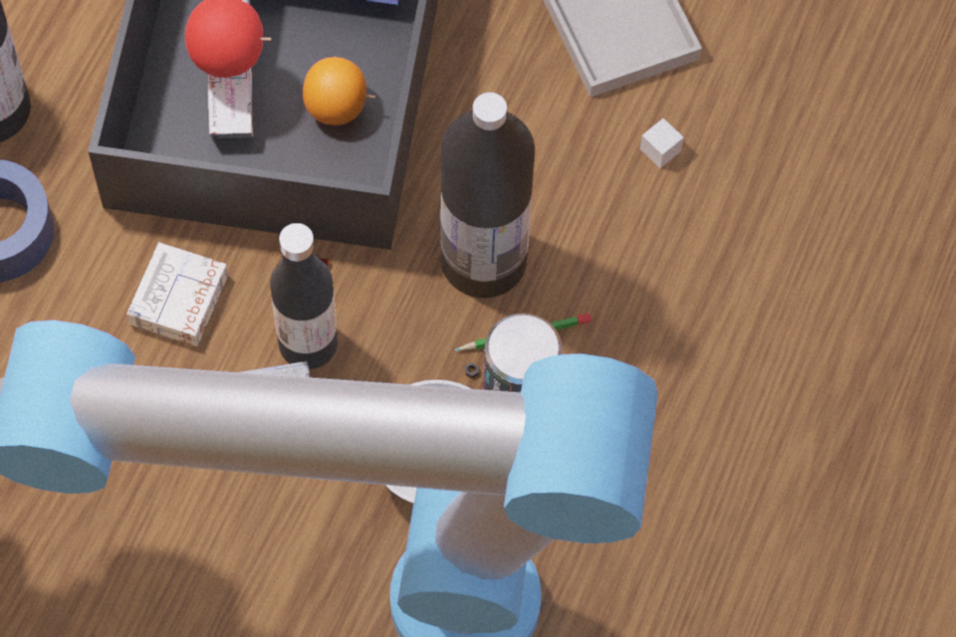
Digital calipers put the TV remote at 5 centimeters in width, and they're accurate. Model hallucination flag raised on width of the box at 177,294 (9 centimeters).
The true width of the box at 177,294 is 8 centimeters.
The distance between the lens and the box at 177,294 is 248 centimeters.
